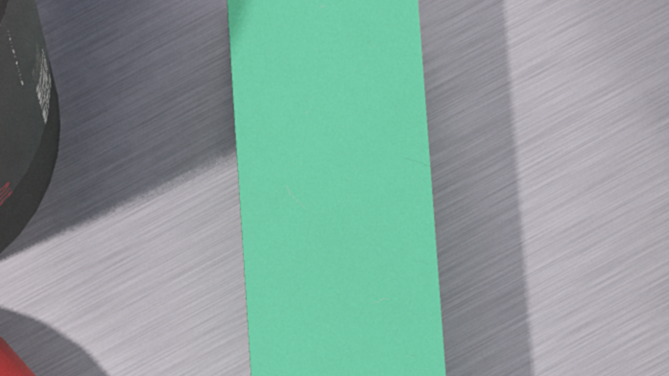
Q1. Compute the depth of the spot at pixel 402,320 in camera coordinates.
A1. roughly 818mm

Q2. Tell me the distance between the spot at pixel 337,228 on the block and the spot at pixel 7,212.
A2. roughly 77mm

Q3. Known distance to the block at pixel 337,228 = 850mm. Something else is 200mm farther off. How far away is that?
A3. 1050mm

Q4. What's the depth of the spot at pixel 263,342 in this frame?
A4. roughly 845mm

